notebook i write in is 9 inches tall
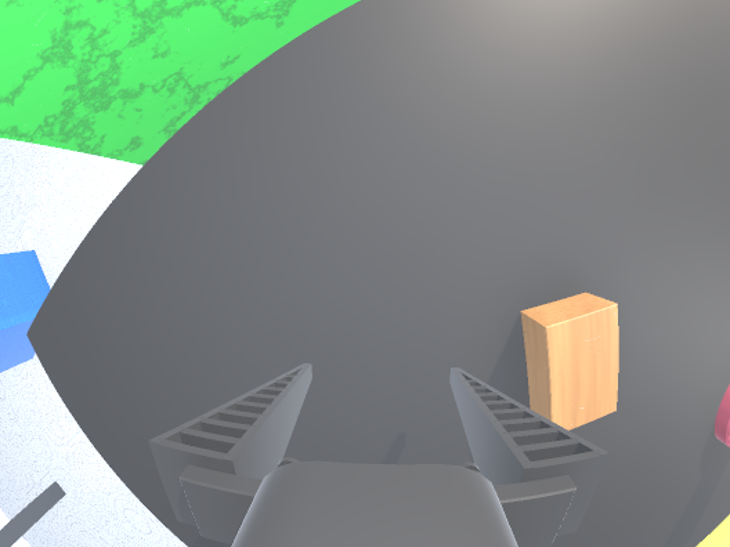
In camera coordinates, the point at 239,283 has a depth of 7 inches.
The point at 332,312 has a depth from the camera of 7 inches.
